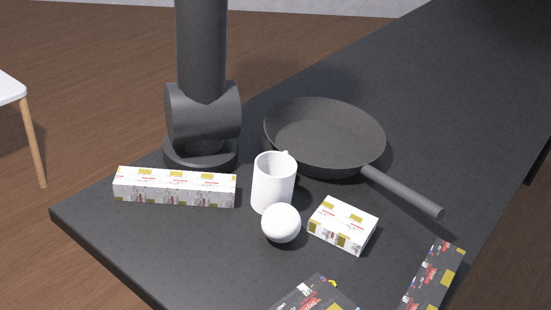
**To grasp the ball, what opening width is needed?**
0.06 meters

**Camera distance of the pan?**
0.977 meters

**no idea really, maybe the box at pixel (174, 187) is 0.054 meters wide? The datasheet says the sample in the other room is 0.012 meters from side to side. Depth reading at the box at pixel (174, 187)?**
0.779 meters

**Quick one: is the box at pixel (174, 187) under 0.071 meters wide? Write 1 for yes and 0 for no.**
1

